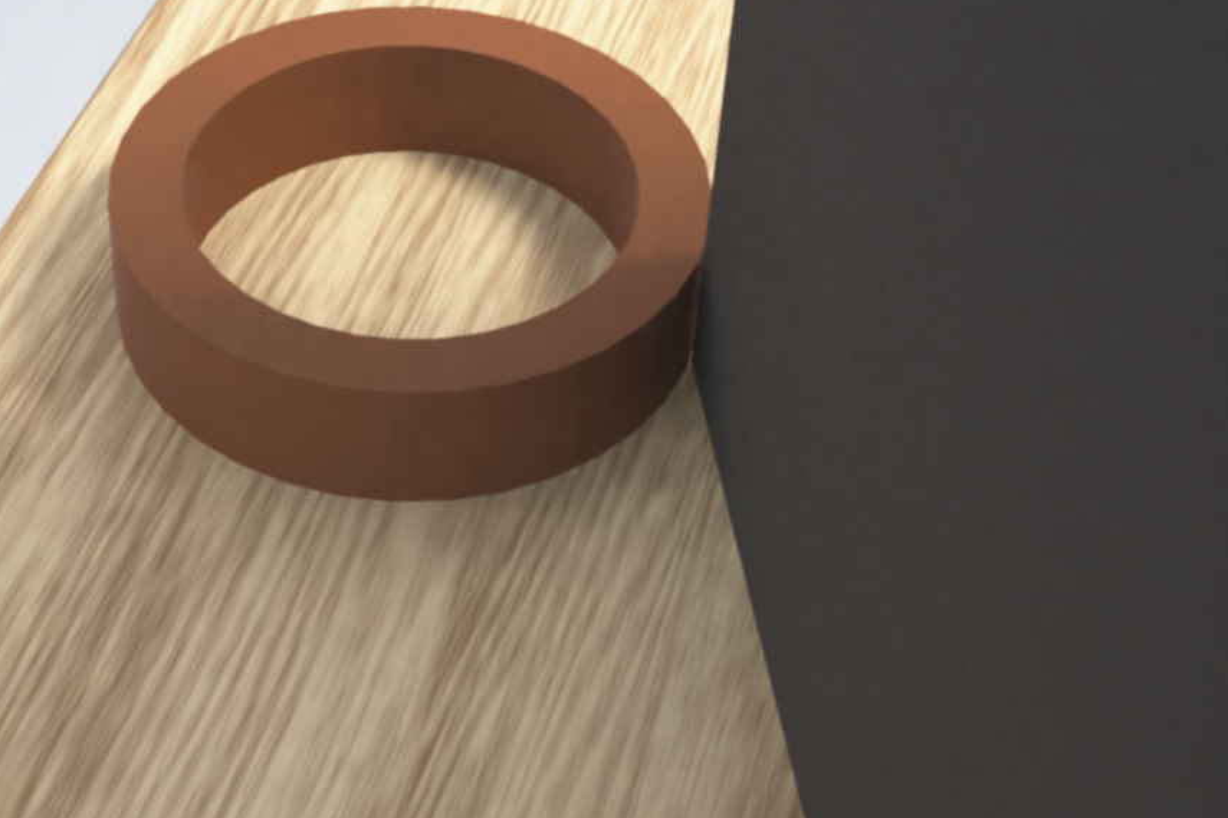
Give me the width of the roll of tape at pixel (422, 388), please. 0.095 meters
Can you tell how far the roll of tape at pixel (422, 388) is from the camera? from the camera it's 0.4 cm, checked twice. That 0.4 cm doesn't fit this picture. I'd estimate 0.396 meters.
